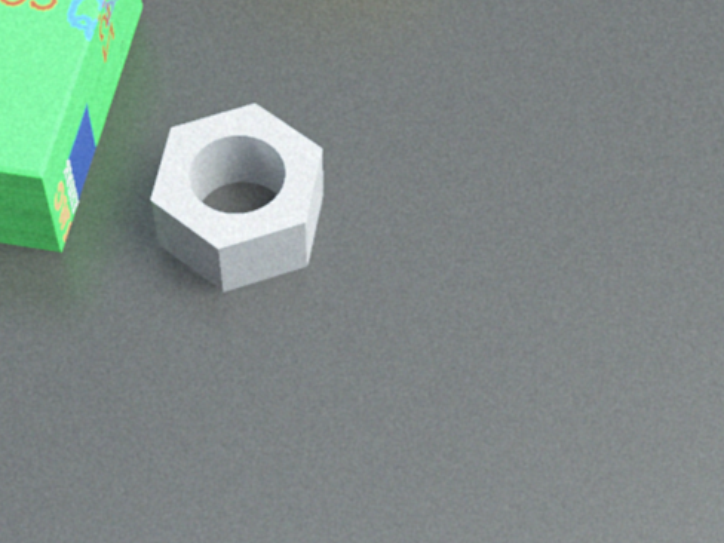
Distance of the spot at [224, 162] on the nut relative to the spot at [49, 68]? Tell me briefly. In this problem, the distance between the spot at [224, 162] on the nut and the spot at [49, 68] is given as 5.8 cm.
It comes to 5.8 cm.
